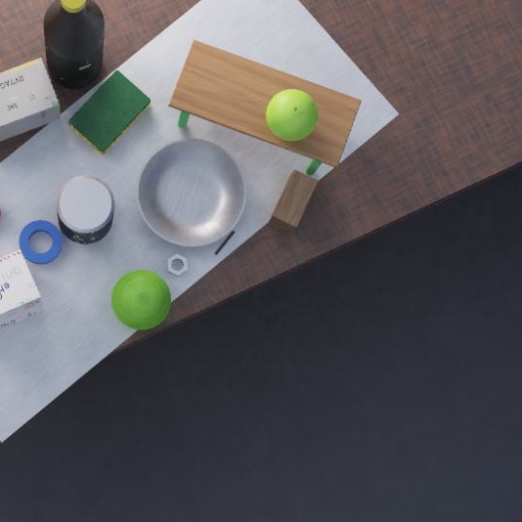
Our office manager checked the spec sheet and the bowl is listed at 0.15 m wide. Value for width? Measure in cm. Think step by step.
Real size = 15.0 cm, as given
Answer: 15.0 cm
